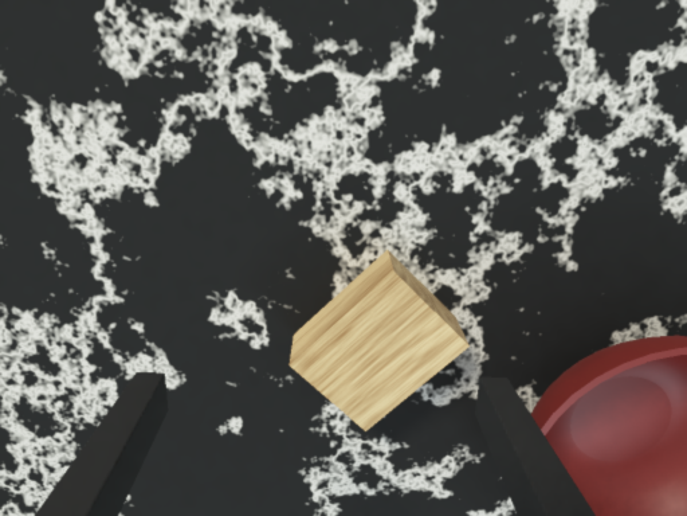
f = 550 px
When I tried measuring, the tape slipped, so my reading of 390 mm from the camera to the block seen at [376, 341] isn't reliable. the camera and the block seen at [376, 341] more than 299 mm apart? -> No.
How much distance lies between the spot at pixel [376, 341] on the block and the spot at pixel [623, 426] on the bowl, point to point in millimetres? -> 136 mm.
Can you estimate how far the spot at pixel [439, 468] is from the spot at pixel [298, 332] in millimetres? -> 102 mm.
